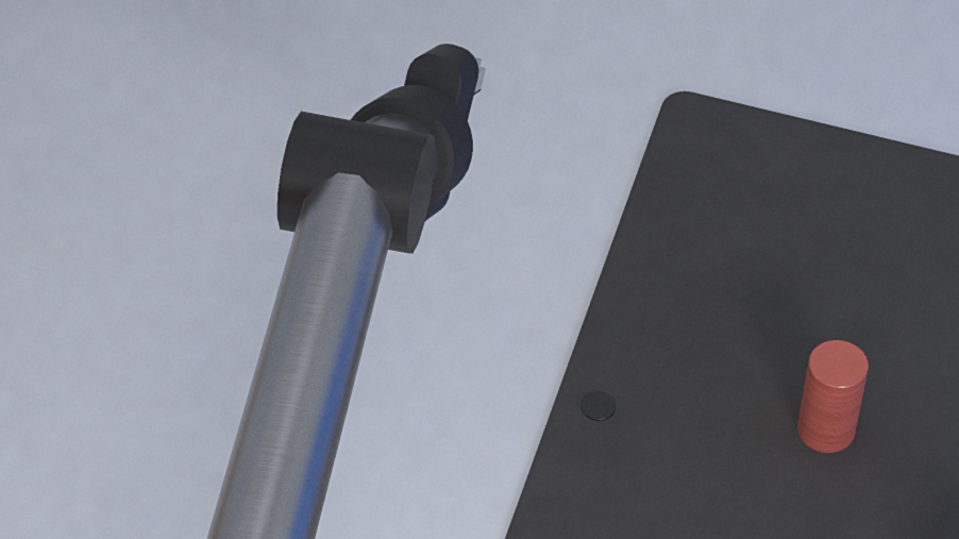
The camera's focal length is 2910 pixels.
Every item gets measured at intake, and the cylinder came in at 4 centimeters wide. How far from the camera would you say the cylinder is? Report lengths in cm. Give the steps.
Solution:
Real size = 4.0 cm, as given
Edges: (804, 390), (860, 402)
Size in the image = sqrt((860 - 804)^2 + (402 - 390)^2) = 57 px
Depth = focal length * real size / size in the image = 2910 * 4.0 / 57 = 204.2 cm
